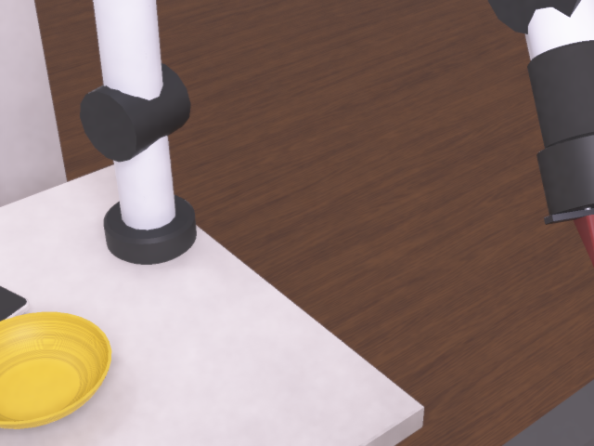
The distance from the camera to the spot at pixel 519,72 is 345.9 cm.
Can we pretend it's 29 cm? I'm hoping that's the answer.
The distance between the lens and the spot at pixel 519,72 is 345.9 cm.
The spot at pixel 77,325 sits 89.5 cm from the camera.
